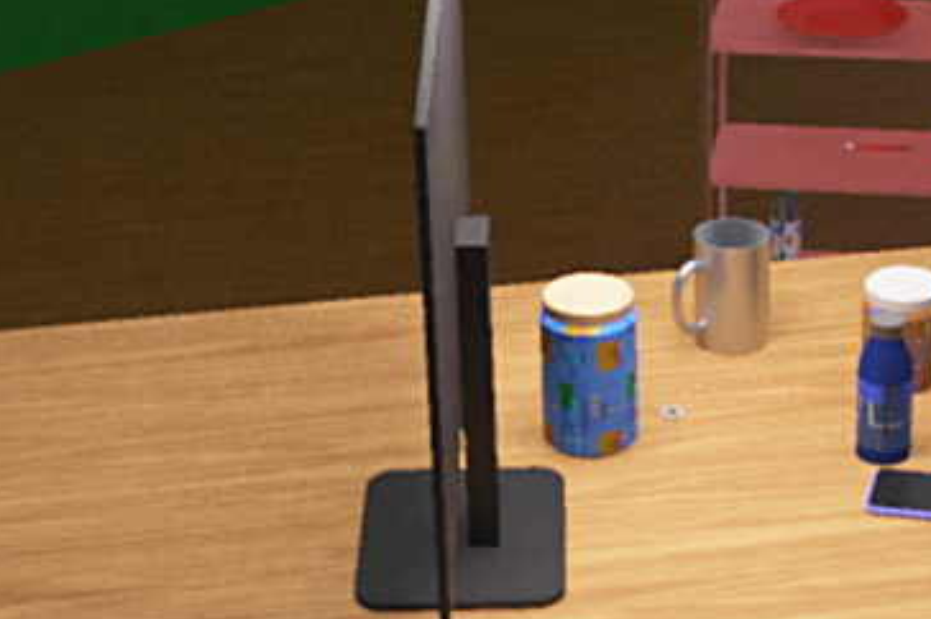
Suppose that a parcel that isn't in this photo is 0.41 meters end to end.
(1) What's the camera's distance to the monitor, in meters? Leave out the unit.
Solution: 2.16
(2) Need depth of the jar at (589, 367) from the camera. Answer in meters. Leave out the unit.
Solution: 2.33
